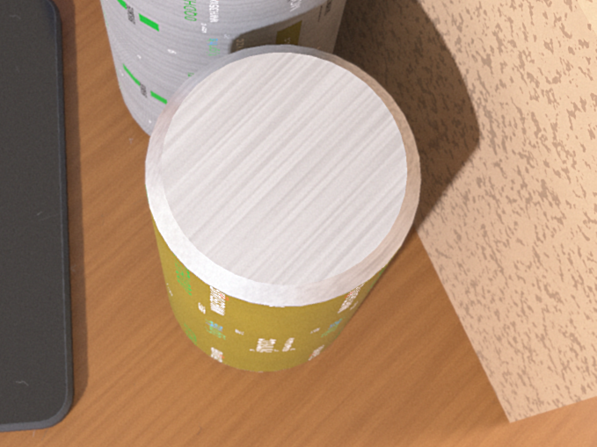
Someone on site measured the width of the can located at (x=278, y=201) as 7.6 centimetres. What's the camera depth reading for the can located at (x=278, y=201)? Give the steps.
Physical size ~ 7.6 cm (your figure)
Edge pixels: (156, 122), (378, 277)
Apparent size = sqrt((378 - 156)**2 + (277 - 122)**2) = 271 px
Focal length ~ 1030 px
Depth = focal length * physical size / apparent size = 1030 * 7.6 / 271 = 28.9 cm
